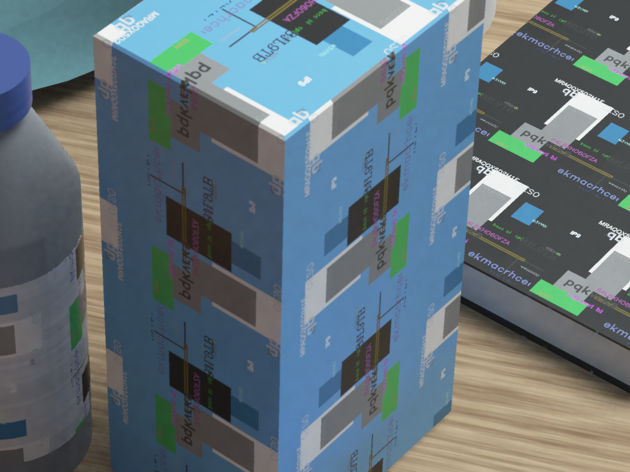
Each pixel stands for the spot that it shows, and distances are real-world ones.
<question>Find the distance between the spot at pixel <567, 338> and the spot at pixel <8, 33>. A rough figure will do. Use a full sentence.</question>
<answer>The Euclidean distance from the spot at pixel <567, 338> to the spot at pixel <8, 33> measures 24 cm.</answer>
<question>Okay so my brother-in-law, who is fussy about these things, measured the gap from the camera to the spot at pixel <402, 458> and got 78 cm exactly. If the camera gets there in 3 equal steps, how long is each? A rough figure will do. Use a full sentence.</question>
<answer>That comes to 26 cm.</answer>
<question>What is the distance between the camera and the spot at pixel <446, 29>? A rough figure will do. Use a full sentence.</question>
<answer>The spot at pixel <446, 29> sits 68 cm from the camera.</answer>
